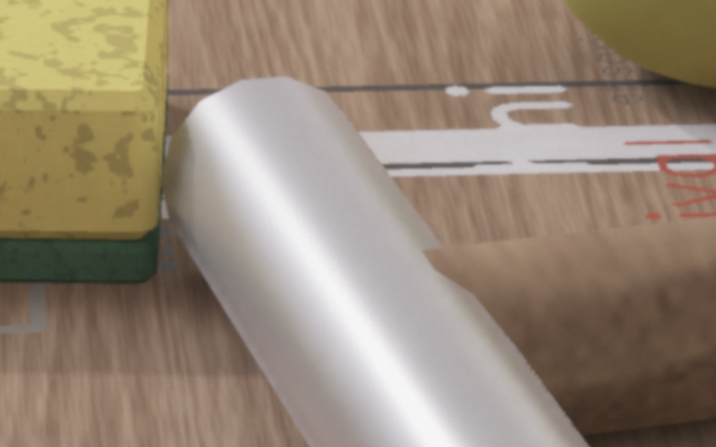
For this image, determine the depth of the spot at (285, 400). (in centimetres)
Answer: 56.7 cm
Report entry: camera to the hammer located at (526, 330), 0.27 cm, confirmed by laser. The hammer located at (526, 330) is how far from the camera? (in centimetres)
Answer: I think there's been a mix-up: it looks like 56.1 cm, not 0.27 cm.
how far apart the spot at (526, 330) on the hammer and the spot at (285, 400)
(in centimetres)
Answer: 3 cm
